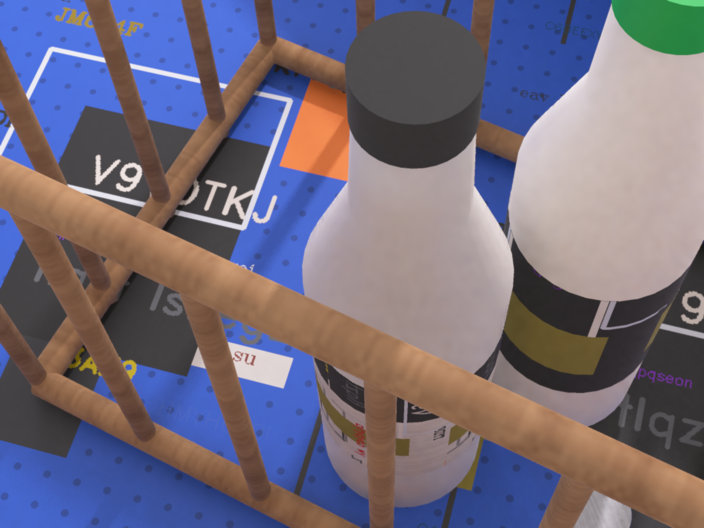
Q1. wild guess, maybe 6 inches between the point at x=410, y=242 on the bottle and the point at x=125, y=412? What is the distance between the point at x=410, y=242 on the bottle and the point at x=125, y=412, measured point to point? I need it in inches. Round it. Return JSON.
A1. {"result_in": 7}

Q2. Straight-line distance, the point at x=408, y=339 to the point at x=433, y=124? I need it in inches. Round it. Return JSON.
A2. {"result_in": 3}

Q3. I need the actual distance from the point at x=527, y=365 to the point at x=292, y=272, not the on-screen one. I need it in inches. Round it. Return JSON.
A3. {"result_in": 5}

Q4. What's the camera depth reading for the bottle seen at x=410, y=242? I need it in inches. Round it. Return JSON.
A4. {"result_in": 11}

